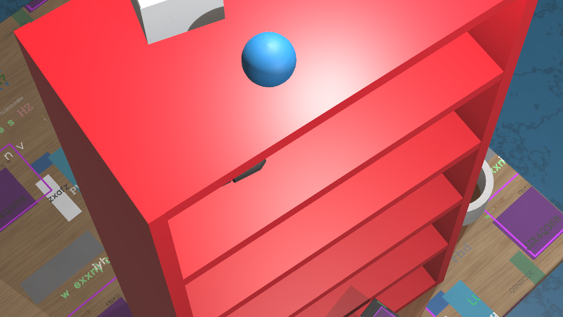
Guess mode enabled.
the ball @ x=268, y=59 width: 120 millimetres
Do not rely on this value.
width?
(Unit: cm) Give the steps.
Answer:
Distance from the camera ≈ 79.5 cm
Endpoints: (249, 40), (288, 79)
Span in pixels = √((288 − 249)² + (79 − 40)²) = 55 px
Focal length ≈ 1120 px
True span = distance from the camera × span in pixels ÷ focal length = 79.5 × 55 ÷ 1120 = 3.9 cm
